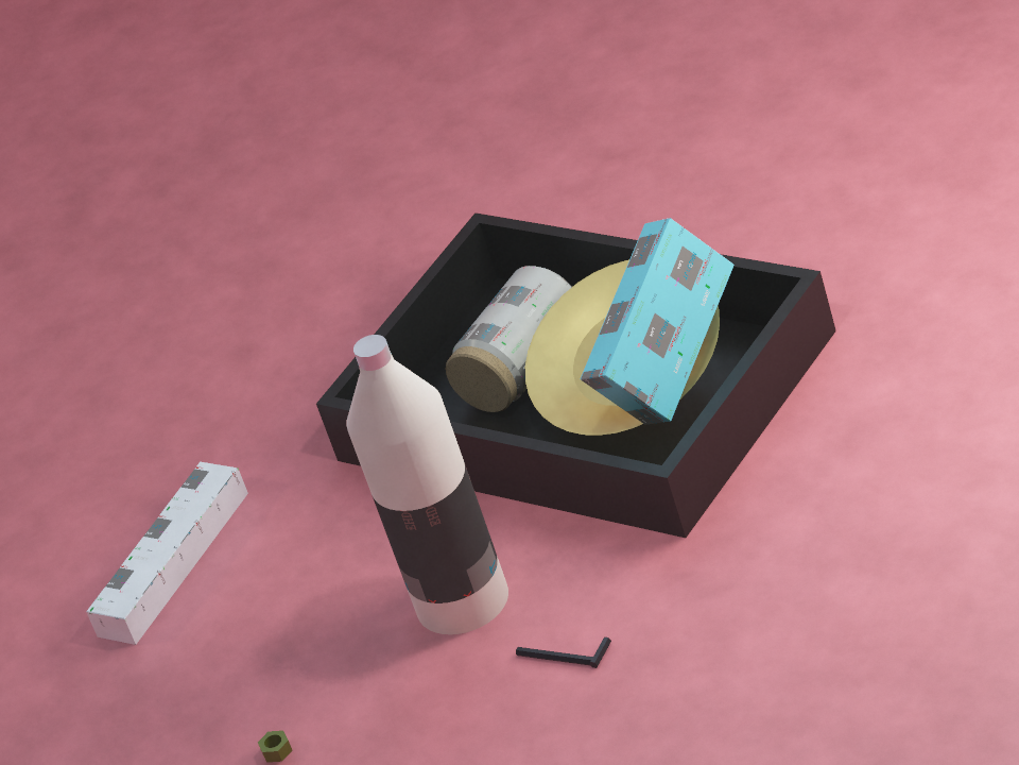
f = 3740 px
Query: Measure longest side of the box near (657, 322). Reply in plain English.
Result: It's 18 cm long.
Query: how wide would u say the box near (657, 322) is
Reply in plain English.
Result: I'd say 9 cm.
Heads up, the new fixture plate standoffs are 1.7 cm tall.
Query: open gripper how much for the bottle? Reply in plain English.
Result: roughly 9 cm
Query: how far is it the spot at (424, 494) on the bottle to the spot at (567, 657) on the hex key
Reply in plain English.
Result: It comes to 20 cm.
